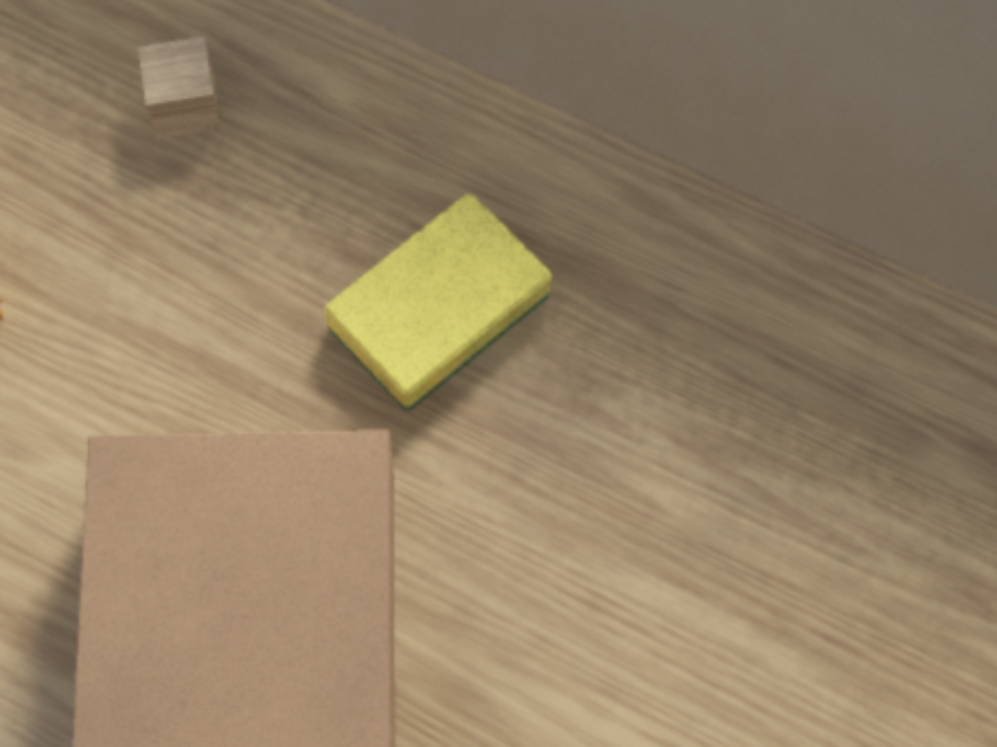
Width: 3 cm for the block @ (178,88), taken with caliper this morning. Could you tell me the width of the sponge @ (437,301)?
5.7 cm

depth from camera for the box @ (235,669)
The camera is 70 cm from the box @ (235,669).

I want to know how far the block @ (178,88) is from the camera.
The depth is 80.8 cm.

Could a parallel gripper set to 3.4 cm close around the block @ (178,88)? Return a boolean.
True

